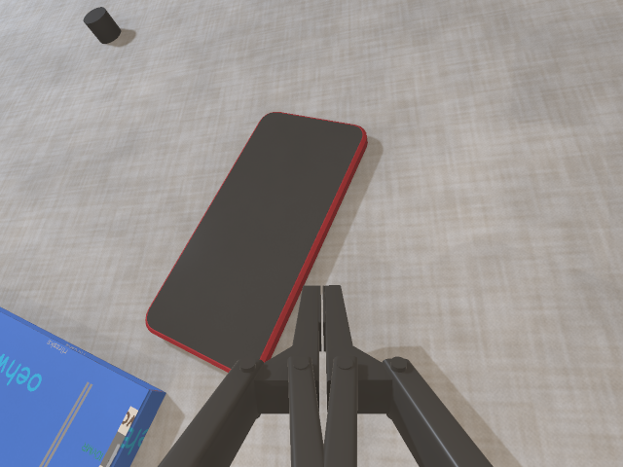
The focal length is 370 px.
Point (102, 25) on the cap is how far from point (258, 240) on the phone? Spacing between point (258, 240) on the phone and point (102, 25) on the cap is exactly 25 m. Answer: I think there's been a mix-up: it looks like 0.26 m, not 25 m.
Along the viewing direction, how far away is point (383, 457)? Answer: 0.138 m
